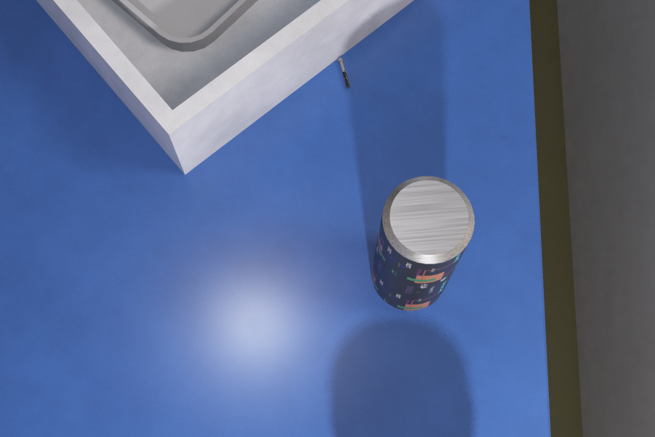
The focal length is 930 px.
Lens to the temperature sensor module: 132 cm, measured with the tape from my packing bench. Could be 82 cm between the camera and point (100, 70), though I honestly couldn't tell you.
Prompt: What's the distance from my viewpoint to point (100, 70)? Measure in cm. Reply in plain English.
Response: Approximately 69 cm.

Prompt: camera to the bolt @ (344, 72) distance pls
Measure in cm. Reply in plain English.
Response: Roughly 70 cm from the viewpoint.

